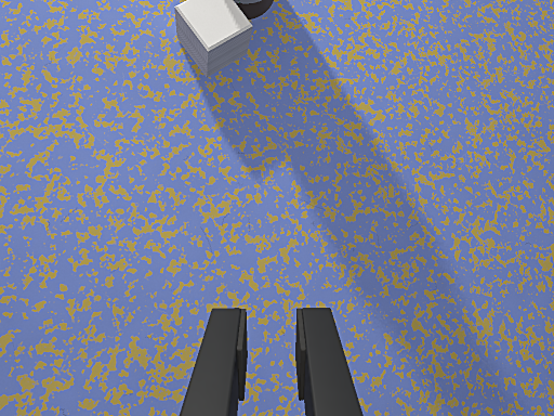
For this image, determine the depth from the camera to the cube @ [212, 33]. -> 199 mm.
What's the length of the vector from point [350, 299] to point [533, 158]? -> 161 mm.
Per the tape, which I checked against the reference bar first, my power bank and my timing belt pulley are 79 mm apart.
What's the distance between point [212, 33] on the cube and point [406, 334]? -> 195 mm.
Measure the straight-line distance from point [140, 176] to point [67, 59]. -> 75 mm.
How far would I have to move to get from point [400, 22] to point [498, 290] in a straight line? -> 183 mm.
